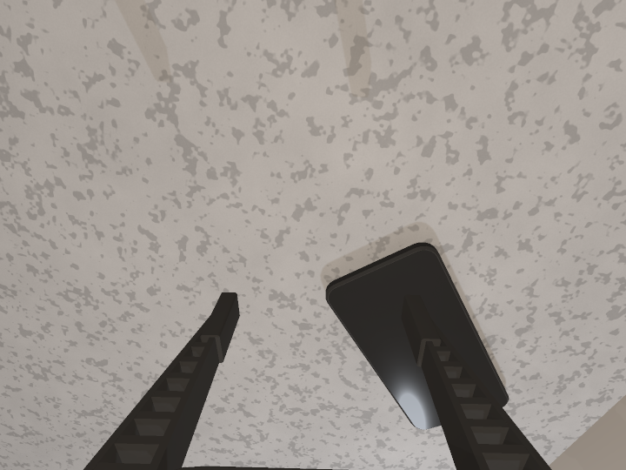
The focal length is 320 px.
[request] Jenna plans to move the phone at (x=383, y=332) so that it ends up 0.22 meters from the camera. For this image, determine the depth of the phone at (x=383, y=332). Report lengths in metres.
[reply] 0.217 m.
